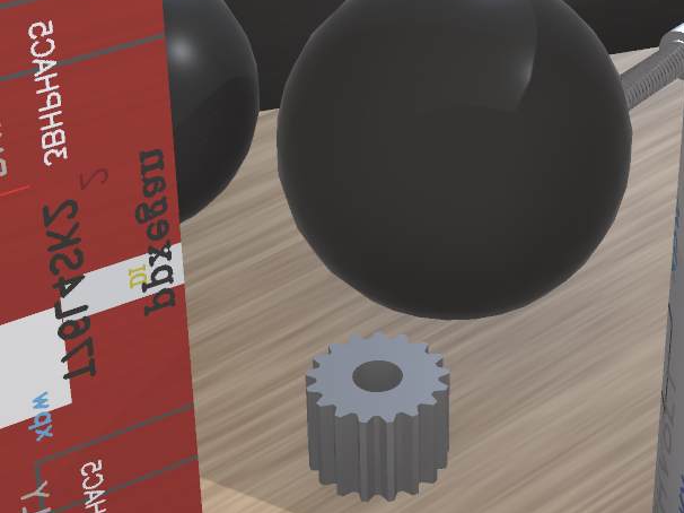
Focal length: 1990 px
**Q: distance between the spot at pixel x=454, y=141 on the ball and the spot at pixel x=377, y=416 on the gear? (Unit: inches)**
1.9 in.

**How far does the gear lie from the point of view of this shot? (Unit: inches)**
13 in.

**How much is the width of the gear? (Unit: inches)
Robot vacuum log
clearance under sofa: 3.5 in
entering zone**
0.9 in.

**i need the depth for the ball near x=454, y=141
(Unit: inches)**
13.4 in.

